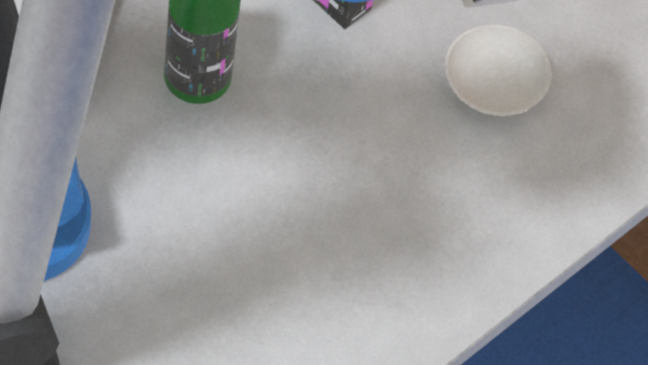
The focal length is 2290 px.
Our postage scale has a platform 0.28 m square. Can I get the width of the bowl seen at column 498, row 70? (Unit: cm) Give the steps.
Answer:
Depth: about 230.7 cm
Edge pixels: (445, 70), (551, 70)
Apparent span = 551 - 445 = 106 px
Physical span = depth * apparent span / focal length = 230.7 * 106 / 2290 = 10.7 cm
